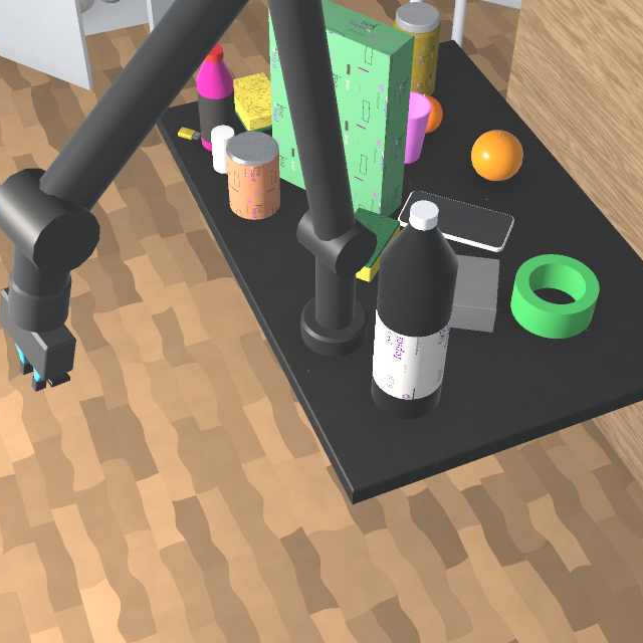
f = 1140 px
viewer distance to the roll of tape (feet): 4.9
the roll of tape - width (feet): 0.4
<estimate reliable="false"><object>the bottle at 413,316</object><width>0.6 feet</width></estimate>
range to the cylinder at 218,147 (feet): 5.5
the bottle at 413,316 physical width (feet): 0.3
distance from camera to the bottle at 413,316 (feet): 4.2
